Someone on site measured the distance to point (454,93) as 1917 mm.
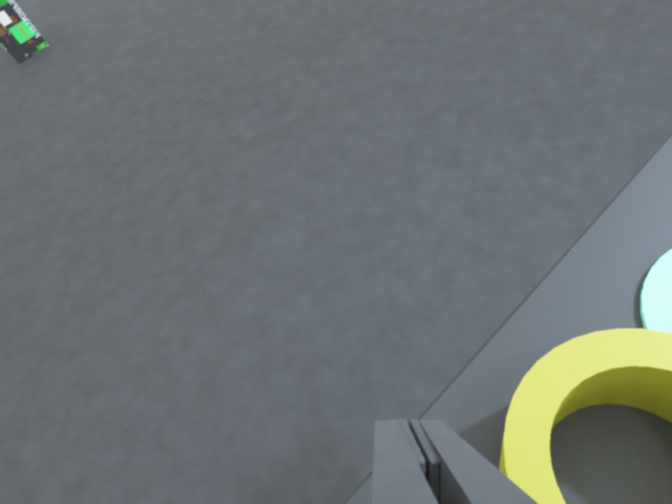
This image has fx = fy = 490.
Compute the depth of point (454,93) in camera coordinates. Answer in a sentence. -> It's 1917 mm.
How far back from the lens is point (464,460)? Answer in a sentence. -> It's 122 mm away.
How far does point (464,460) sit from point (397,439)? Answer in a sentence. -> I get 22 mm.
